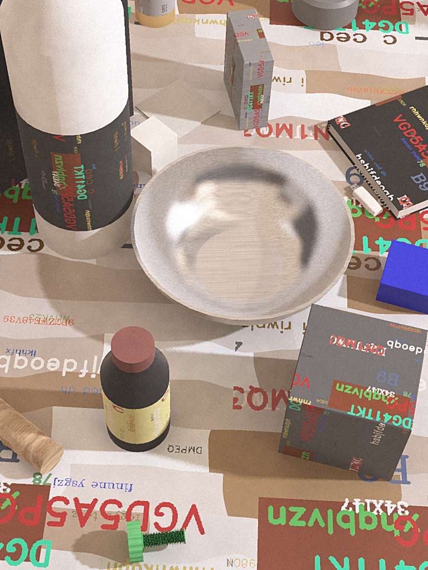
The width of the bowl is 7.2 inches.
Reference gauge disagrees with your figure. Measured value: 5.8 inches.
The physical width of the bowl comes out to 5.8 inches.
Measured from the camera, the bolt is 21.9 inches away.
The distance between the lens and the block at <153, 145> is 28.2 inches.
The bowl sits 27.6 inches from the camera.
